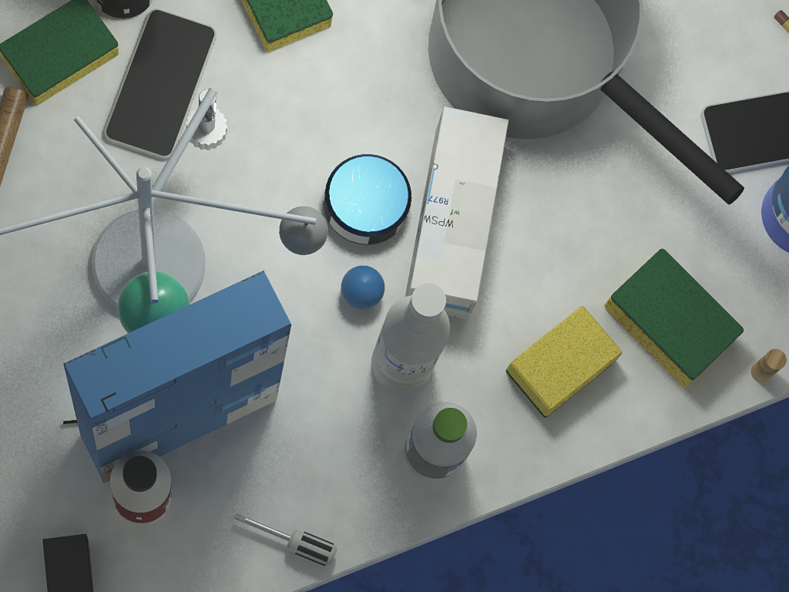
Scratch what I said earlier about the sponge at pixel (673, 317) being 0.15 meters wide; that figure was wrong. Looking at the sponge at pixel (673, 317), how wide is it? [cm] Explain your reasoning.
Distance from the camera ≈ 201.0 cm
Opposite edges: (631, 276), (714, 358)
Span in the image = √((714 - 631)² + (358 - 276)²) = 117 px
Focal length ≈ 2070 px
Physical span = distance from the camera · span in the image / focal length = 201.0 · 117 / 2070 = 11.4 cm
